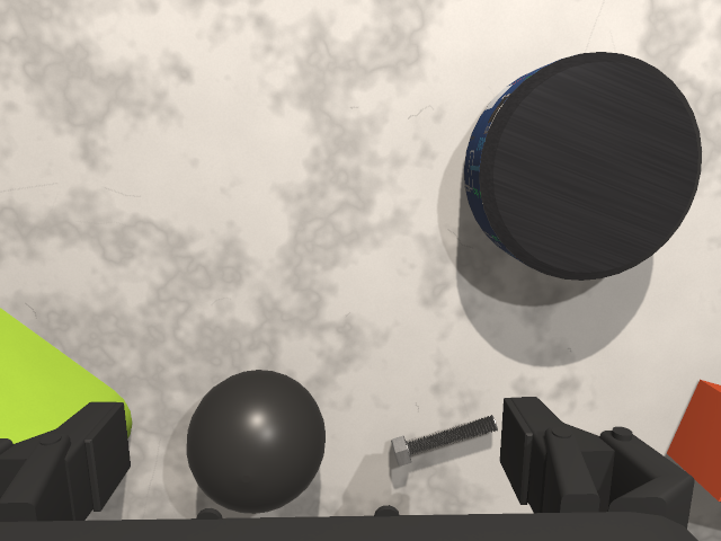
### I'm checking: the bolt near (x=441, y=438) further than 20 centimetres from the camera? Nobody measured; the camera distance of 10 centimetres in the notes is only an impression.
yes

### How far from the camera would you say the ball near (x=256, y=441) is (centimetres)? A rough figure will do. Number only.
20

